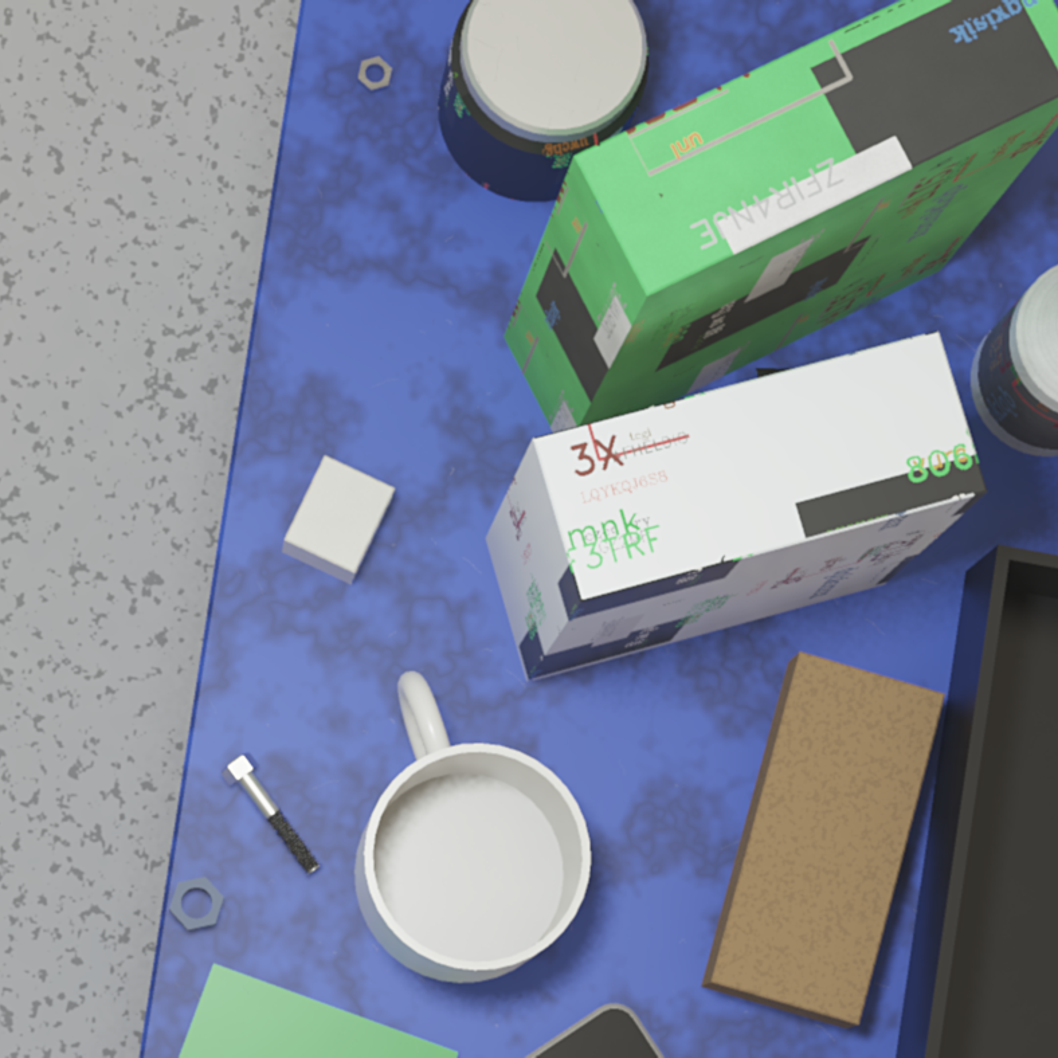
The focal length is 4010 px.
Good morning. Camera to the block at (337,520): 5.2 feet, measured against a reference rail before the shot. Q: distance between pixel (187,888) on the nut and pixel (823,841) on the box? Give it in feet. 0.8 feet.
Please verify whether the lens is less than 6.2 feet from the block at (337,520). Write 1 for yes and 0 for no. 1
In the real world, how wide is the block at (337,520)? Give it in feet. 0.1 feet.
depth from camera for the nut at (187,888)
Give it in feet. 5.2 feet.
